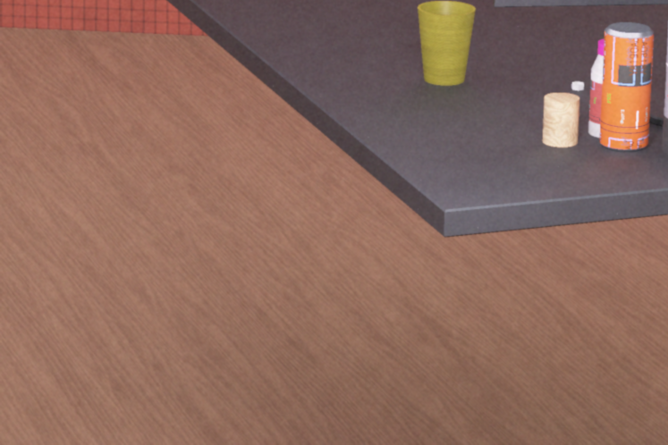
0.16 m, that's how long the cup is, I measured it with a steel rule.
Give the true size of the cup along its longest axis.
0.16 m
